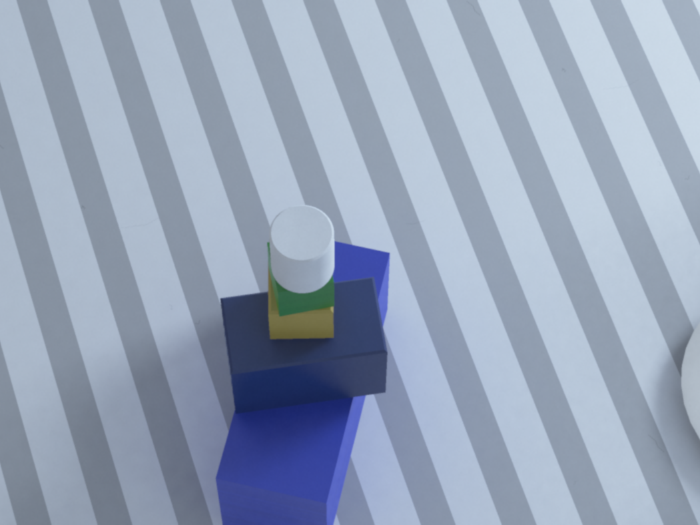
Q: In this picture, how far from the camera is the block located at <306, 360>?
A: ~1161 millimeters.
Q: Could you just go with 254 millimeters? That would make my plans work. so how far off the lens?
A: ~1161 millimeters.
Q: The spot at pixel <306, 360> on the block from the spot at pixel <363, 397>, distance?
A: ~135 millimeters.
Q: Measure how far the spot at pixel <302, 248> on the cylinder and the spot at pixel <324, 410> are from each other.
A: ~162 millimeters.
